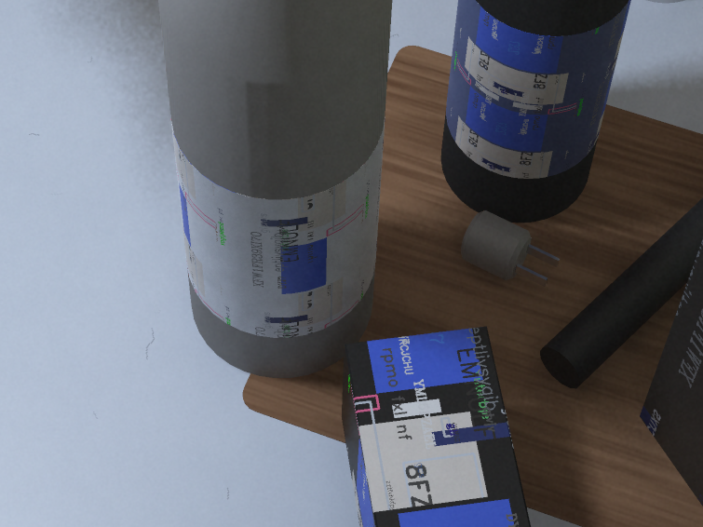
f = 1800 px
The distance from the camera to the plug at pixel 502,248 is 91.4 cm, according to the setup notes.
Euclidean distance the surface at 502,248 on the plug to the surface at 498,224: 1.3 cm.
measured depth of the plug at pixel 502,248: 91.4 cm.
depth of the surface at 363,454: 80 cm.
